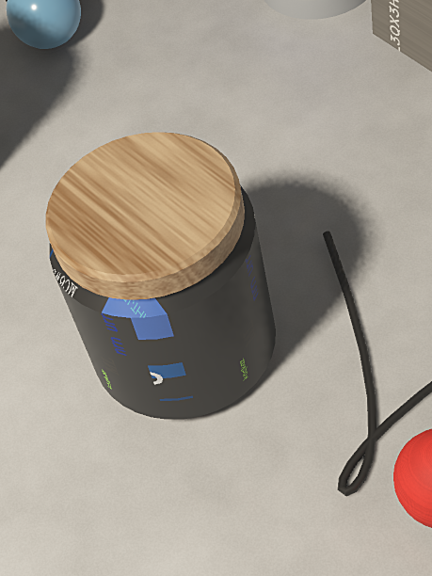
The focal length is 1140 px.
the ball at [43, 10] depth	64 cm.
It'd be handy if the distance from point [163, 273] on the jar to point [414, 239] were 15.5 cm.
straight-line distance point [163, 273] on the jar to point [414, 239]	16.7 cm.
